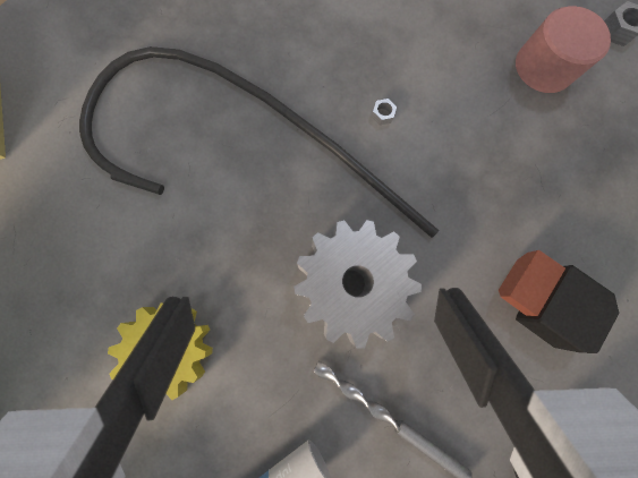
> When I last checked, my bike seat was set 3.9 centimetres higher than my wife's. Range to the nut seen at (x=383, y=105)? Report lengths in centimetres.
14.8 cm.
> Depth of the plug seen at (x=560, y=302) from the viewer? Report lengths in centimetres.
12.1 cm.
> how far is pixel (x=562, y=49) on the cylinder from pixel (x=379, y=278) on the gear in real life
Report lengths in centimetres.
12.4 cm.
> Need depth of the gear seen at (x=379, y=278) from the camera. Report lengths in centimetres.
11.7 cm.
